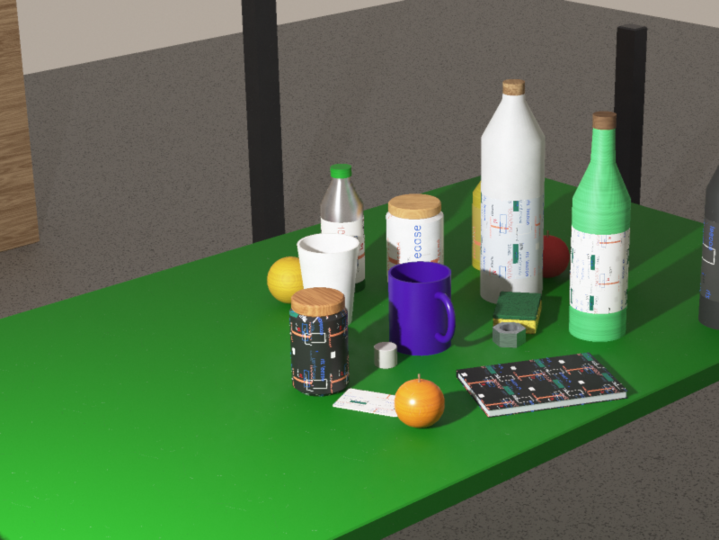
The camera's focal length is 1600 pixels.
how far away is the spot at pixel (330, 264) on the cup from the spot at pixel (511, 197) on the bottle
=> My estimate is 0.27 metres.
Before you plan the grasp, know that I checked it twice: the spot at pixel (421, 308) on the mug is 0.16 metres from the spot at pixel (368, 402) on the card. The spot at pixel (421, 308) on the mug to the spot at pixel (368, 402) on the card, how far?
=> Straight line: 0.16 metres.
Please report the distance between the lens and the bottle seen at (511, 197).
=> The depth is 2.05 metres.
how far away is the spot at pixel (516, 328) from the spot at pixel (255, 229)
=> It comes to 2.06 metres.
